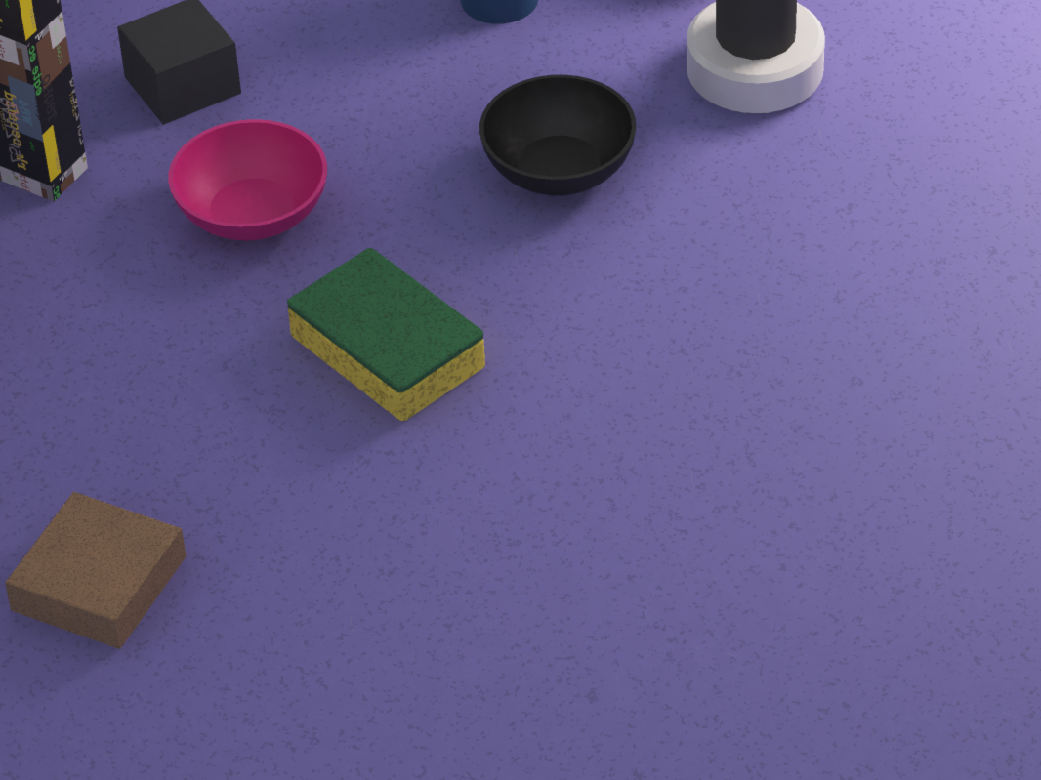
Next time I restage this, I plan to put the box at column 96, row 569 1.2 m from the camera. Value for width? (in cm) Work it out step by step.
Distance ≈ 212.8 cm
Endpoints: (32, 546), (160, 592)
Span in pixels = √((160 - 32)² + (592 - 546)²) = 136 px
Focal length ≈ 3560 px
Physical span = distance · span in pixels / focal length = 212.8 · 136 / 3560 = 8.1 cm
